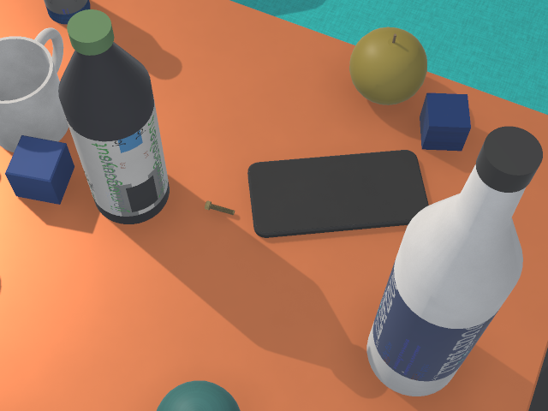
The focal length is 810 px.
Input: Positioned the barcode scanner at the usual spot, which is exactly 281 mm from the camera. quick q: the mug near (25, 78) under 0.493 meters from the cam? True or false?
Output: false
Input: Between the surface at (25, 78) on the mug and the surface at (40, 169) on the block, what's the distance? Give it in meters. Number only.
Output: 0.123
